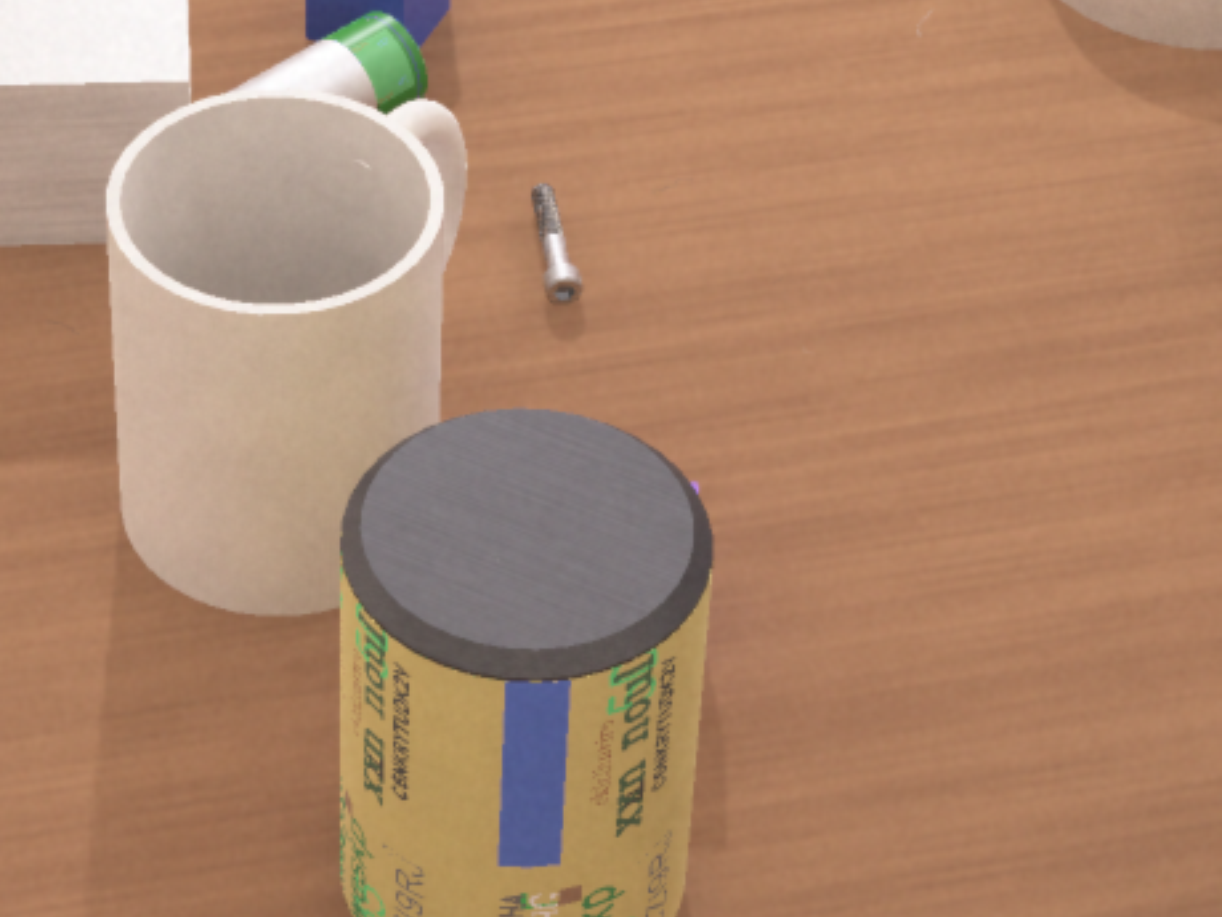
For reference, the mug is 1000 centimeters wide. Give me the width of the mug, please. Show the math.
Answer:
1000 centimeters can't be right, so I'll go by the picture.
Depth ~ 96.6 cm
Edges: (112, 336), (440, 367)
Size in the image = sqrt((440 - 112)**2 + (367 - 336)**2) = 329 px
Focal length ~ 4370 px
Real size = depth * size in the image / focal length = 96.6 * 329 / 4370 = 7.3 cm
